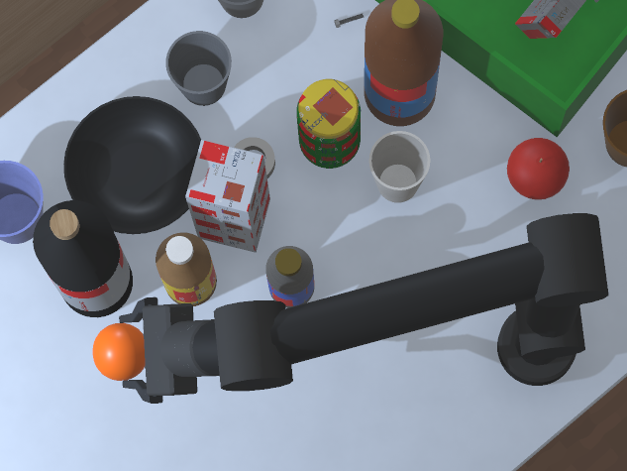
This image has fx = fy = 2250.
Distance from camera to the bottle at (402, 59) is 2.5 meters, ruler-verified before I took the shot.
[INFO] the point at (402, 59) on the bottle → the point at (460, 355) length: 0.39 meters.
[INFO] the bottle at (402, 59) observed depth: 2.5 meters.
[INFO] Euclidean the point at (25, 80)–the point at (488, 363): 1.17 meters.
